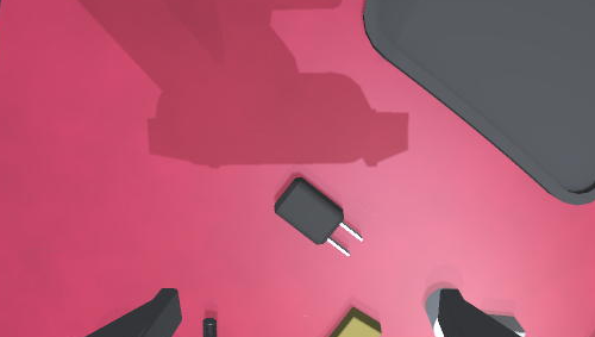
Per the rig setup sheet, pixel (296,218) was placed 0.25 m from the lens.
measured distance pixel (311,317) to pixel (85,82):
0.2 m.
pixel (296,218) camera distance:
0.25 m.
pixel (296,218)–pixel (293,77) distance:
0.08 m.
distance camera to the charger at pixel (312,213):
0.25 m.
